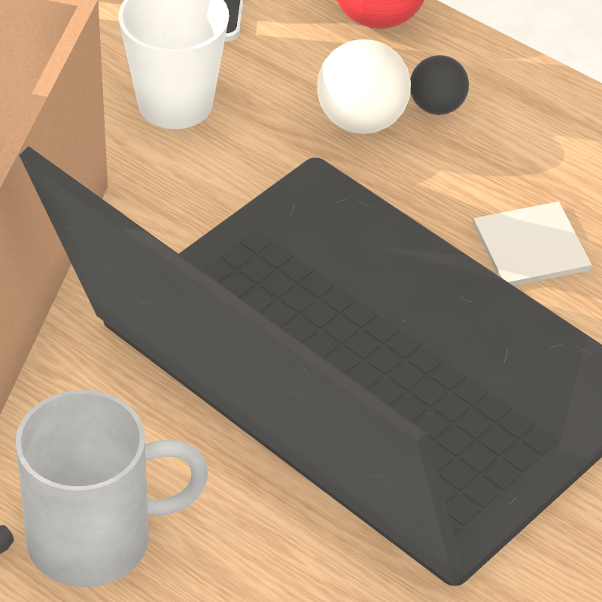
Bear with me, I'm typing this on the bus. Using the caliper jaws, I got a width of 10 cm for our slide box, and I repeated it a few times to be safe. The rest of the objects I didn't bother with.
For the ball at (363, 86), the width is 7 cm.
